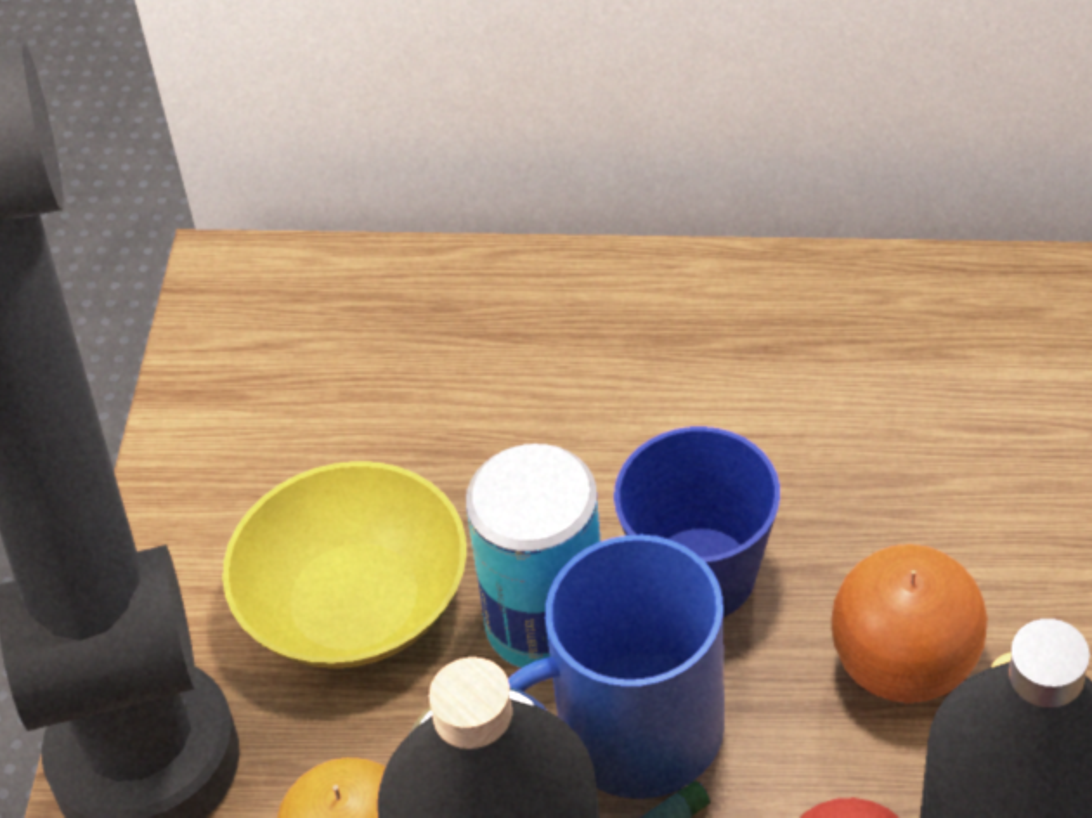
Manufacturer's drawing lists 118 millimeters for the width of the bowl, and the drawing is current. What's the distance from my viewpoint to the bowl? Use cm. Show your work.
Physical size ~ 11.8 cm, as given
Endpoints: (264, 644), (427, 481)
Size in pixels = sqrt((427 - 264)**2 + (644 - 481)**2) = 231 px
Focal length ~ 2320 px
Distance from the camera = focal length * physical size / size in pixels = 2320 * 11.8 / 231 = 118.5 cm
